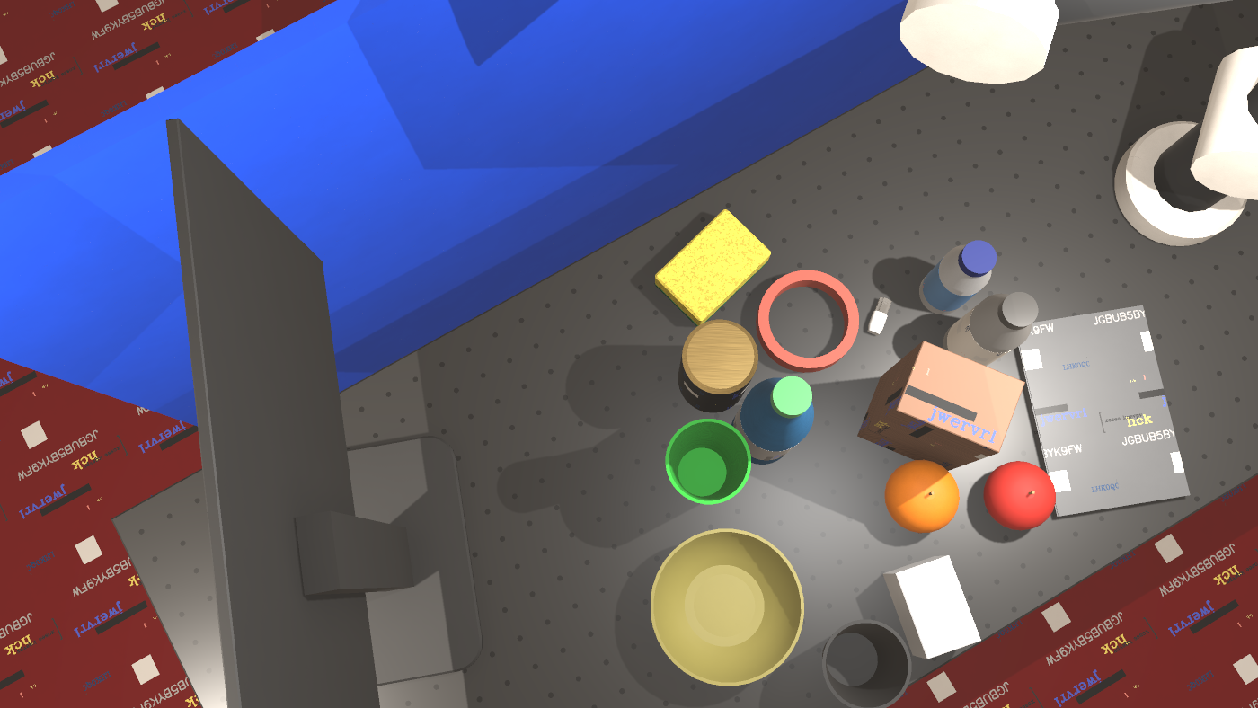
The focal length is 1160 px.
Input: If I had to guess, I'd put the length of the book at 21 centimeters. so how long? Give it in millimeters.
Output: close to 183mm
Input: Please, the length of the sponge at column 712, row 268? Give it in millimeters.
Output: Looks like 100mm.
